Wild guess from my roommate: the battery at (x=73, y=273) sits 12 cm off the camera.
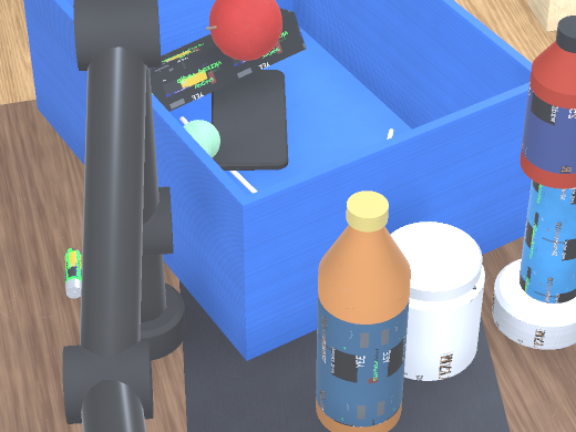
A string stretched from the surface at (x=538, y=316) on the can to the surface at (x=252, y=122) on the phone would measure 37 cm.
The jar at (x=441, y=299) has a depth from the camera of 124 cm.
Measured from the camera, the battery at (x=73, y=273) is 138 cm away.
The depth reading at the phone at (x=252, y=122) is 154 cm.
